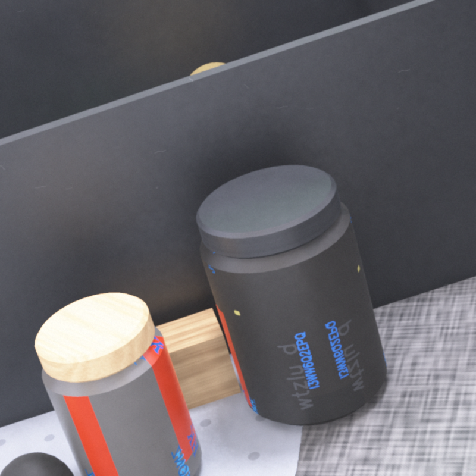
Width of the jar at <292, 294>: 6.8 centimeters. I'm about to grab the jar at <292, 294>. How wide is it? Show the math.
Actual size = 6.8 cm (from the question)
No estimate is needed, so the answer is 6.8 cm.
